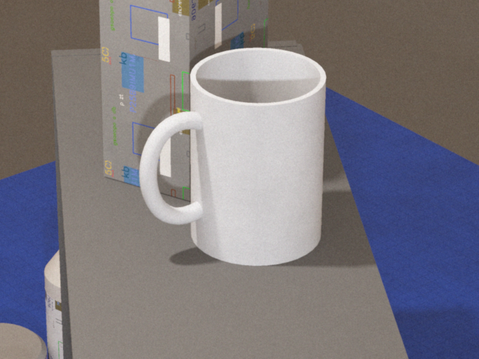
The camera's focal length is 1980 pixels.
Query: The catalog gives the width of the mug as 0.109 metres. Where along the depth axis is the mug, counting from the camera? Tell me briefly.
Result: The camera is 1.145 metres from the mug.
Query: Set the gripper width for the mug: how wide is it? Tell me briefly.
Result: 0.109 metres, going by the figure you gave.
